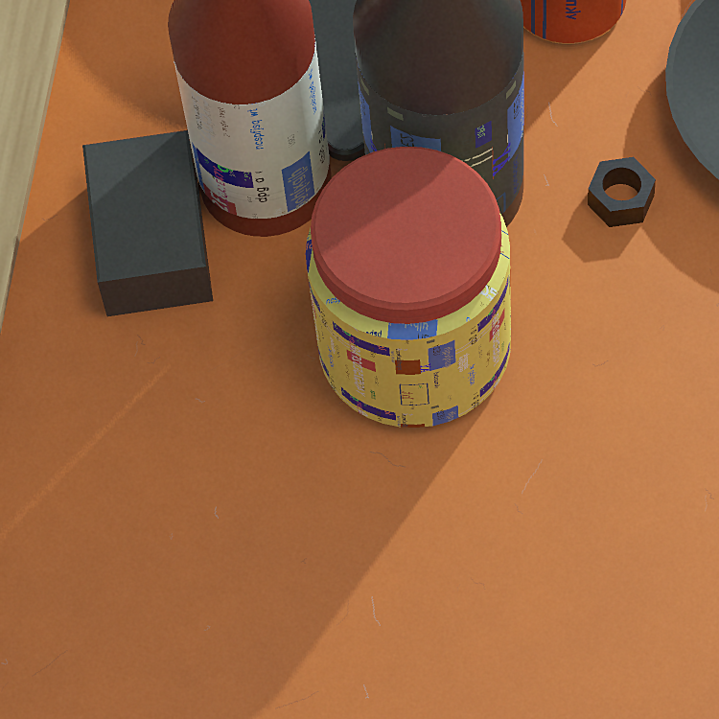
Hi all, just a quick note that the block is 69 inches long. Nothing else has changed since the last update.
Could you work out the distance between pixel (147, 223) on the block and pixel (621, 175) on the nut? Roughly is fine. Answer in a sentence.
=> The distance is about 8 inches.
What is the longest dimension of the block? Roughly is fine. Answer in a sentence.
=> Roughly 3 inches. The 69 inches figure must have the wrong number or unit.
